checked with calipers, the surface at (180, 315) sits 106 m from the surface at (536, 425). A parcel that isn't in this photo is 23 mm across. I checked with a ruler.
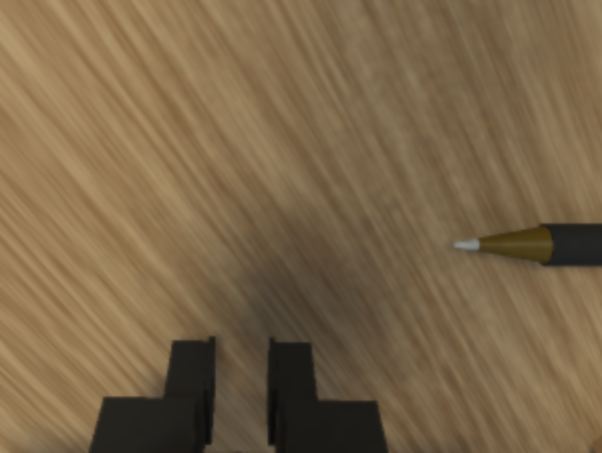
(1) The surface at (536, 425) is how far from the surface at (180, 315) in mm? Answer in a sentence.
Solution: That 106 m doesn't fit this picture. I'd estimate 106 mm.
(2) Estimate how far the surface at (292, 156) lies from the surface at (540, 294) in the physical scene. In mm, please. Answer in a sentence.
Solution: They're about 73 mm apart.
